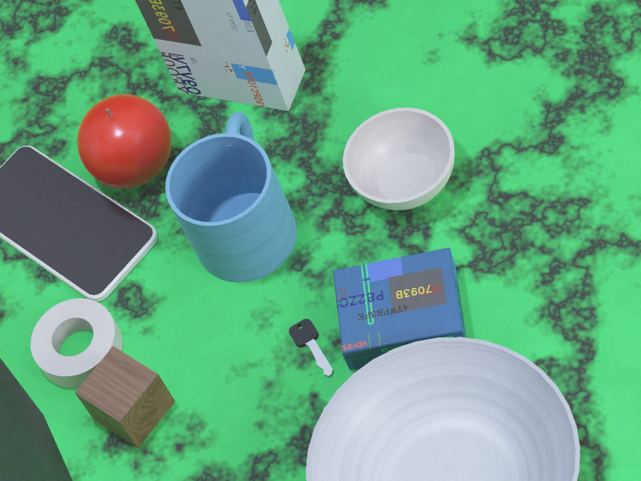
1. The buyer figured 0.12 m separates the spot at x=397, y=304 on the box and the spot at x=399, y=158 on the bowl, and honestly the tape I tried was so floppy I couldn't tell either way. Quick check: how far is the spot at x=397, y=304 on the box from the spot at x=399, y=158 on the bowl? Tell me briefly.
Around 0.14 m, point to point.
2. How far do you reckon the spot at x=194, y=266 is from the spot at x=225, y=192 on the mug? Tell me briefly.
0.06 m
